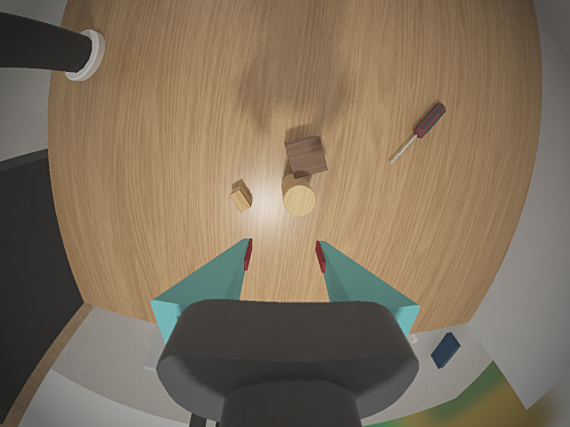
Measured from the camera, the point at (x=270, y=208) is 34.3 cm away.
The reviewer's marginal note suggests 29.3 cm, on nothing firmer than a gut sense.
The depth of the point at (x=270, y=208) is 34.3 cm.
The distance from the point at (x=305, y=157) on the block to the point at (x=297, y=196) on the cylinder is 5.1 cm.
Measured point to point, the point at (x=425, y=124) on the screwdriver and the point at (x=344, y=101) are 12.7 cm apart.
